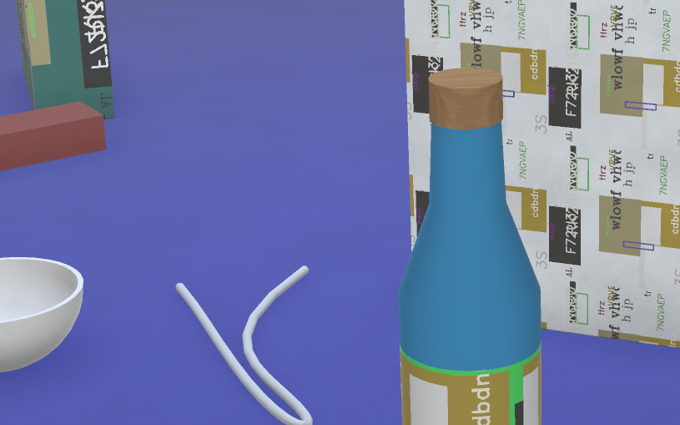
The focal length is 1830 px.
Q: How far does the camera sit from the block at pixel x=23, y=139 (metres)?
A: 1.375 metres.
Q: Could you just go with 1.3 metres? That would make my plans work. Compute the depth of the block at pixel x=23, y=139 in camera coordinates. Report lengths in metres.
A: 1.375 metres.
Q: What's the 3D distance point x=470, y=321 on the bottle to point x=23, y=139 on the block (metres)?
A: 0.703 metres.
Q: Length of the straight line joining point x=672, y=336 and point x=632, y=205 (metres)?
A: 0.08 metres.
